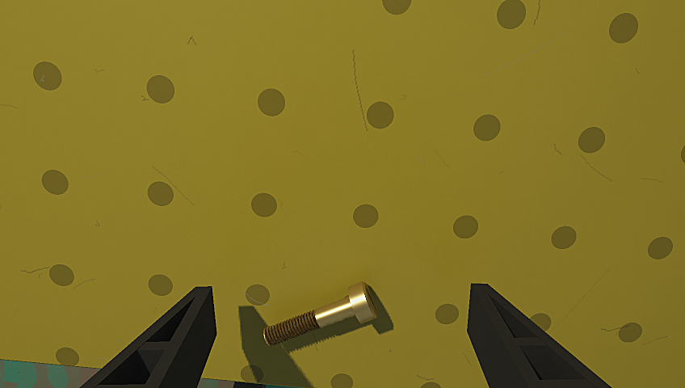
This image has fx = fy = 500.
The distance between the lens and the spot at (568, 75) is 5 in.
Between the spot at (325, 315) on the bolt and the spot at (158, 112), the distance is 3 in.
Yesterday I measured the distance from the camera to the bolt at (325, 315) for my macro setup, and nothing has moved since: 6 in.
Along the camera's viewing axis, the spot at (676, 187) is 6 in out.
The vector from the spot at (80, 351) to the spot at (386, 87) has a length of 5 in.
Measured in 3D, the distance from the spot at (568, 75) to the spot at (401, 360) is 4 in.
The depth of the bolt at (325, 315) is 6 in.
